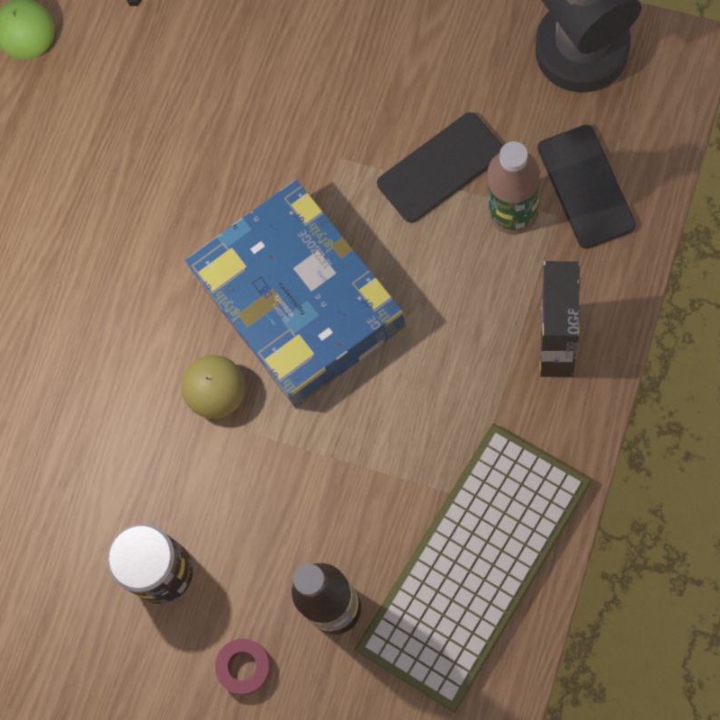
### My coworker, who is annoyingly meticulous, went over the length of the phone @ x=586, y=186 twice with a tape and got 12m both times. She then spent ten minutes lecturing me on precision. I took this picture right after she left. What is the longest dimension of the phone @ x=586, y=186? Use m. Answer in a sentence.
It looks closer to 0.15m, so I'd double-check that 12m.

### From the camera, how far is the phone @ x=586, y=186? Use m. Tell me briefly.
Estimated at 1.82m.

